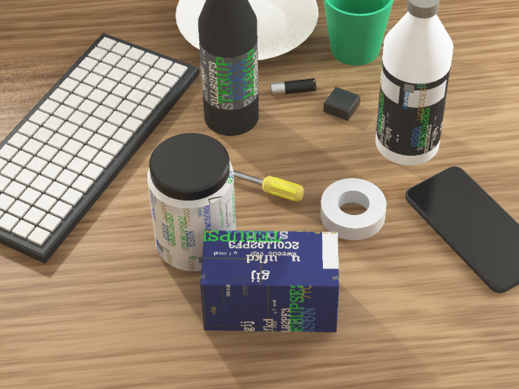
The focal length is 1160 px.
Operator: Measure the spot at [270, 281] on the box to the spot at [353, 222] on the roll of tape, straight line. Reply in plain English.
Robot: Estimated: 14.6 cm.
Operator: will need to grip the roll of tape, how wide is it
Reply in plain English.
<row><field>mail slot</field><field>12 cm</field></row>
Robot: 6.4 cm or so.
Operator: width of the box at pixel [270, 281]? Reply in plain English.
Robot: About 12.2 cm.
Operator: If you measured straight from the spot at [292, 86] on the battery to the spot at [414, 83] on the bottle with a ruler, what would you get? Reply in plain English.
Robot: About 19 cm, straight-line.
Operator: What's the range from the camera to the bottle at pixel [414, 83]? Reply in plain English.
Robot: I'd say 112.9 cm.
